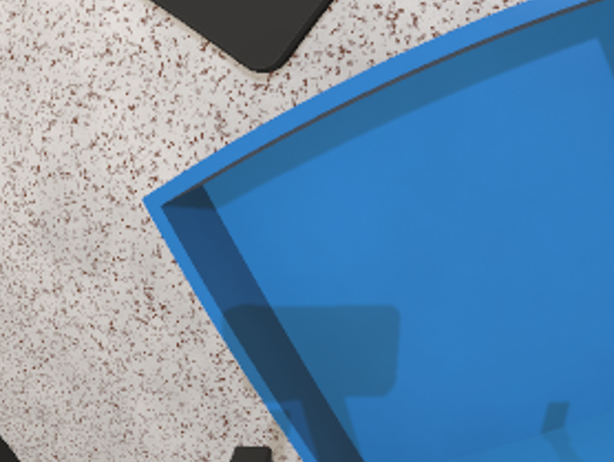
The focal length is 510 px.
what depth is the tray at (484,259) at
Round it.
The camera is 17 centimetres from the tray at (484,259).

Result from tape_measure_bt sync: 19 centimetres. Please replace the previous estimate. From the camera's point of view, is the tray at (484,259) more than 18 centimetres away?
yes

